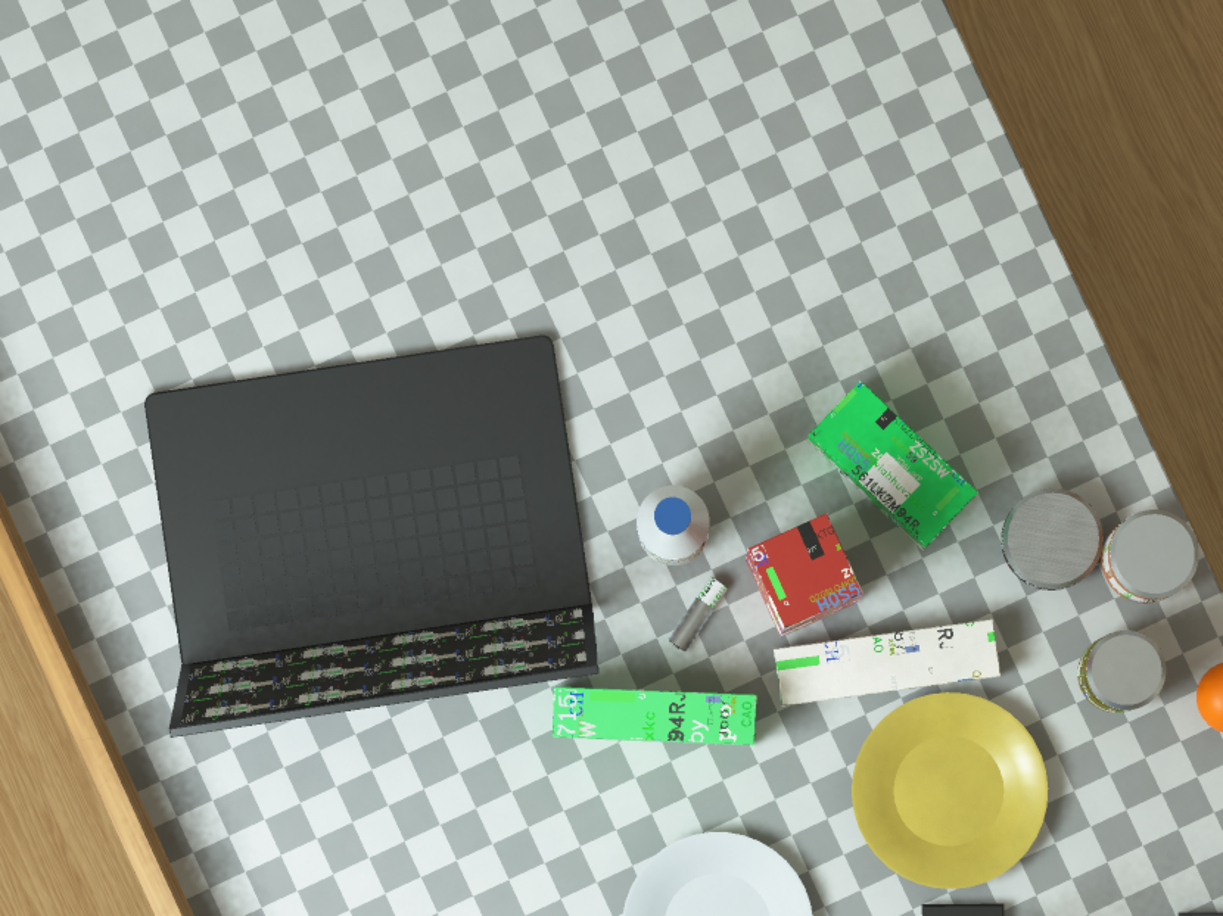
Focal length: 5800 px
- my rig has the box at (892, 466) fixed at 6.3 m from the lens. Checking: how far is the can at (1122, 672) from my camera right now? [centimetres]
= 623
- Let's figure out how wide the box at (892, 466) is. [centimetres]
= 8
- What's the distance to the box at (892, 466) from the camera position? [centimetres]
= 630
